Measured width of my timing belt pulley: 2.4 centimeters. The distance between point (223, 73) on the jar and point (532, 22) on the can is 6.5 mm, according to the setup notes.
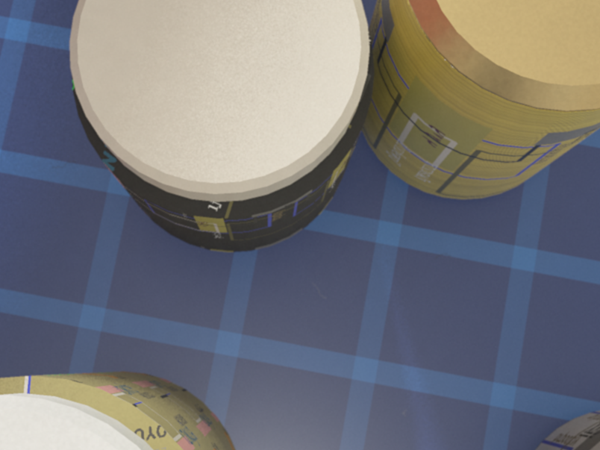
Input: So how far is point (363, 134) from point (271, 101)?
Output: ~10.1 centimeters
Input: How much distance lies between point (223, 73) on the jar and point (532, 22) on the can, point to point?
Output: Roughly 6.5 centimeters. The 6.5 mm figure must have the wrong number or unit.
